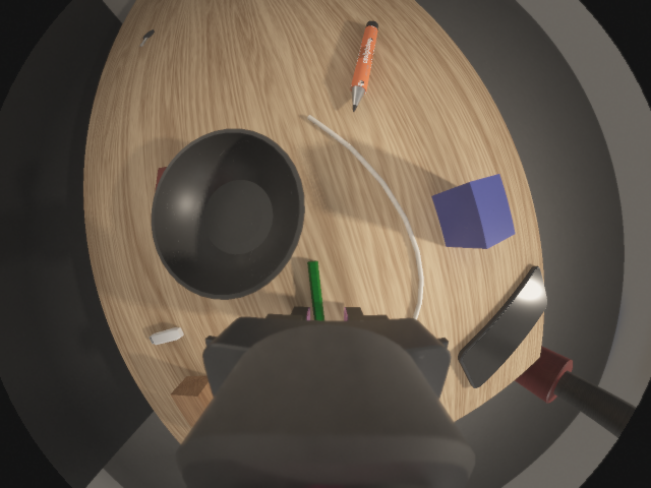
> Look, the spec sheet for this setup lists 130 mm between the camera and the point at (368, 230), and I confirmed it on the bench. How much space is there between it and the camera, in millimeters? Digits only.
130
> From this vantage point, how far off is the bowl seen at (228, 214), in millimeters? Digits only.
123
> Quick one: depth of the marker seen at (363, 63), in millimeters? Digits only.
117
